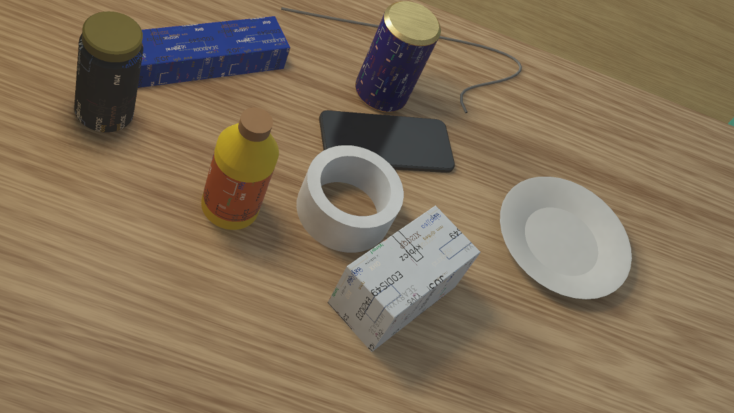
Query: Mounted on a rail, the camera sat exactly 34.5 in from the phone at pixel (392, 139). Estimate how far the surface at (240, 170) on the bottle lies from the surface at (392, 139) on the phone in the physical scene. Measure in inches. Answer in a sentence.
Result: It comes to 8.1 in.
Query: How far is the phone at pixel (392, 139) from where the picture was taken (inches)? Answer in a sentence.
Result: That's given as 34.5 in.
